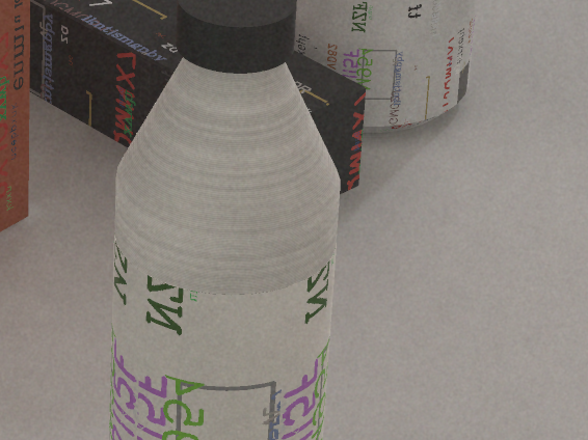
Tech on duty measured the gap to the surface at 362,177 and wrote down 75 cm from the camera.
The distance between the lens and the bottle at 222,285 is 56.3 cm.
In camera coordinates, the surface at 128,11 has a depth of 75.7 cm.
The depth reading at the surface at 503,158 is 76.2 cm.
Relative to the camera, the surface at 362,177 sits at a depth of 75 cm.
